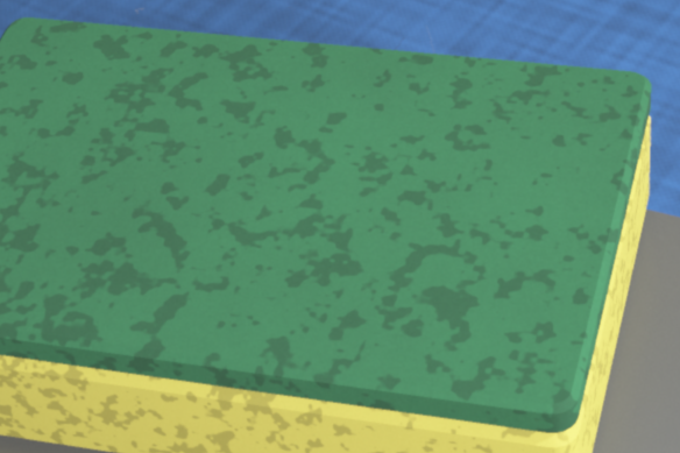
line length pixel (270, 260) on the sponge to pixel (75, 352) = 3 centimetres
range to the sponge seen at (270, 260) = 28 centimetres
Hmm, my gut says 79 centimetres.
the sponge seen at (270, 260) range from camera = 28 centimetres
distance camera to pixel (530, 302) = 26 centimetres
